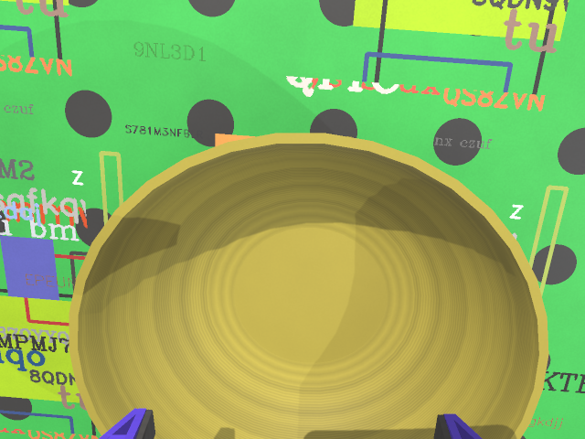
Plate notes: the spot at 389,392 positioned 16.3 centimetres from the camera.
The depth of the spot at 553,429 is 17.5 centimetres.
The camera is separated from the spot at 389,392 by 16.3 centimetres.
